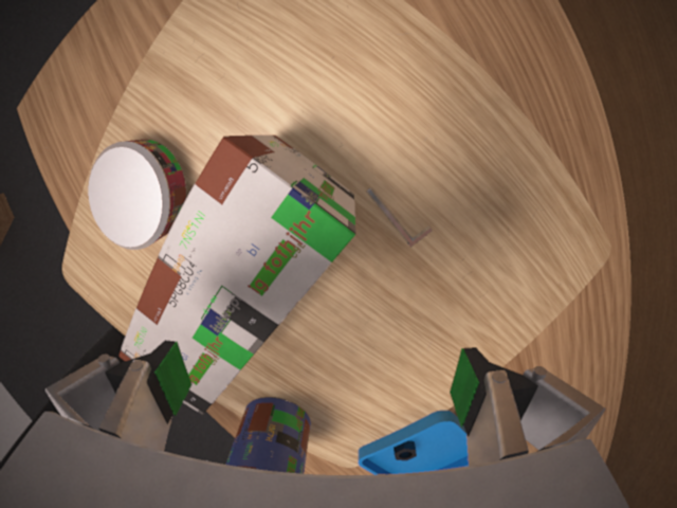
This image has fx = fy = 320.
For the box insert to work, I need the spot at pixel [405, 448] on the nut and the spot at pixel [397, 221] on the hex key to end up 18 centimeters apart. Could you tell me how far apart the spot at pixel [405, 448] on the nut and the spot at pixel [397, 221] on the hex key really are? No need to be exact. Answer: Approximately 26 centimeters.
